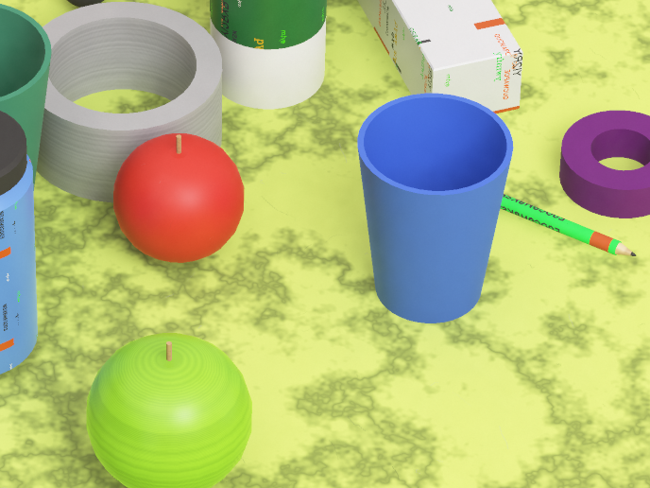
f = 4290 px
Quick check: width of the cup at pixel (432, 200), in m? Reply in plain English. It's about 0.07 m across.
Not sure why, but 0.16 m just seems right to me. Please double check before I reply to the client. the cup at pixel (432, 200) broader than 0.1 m No
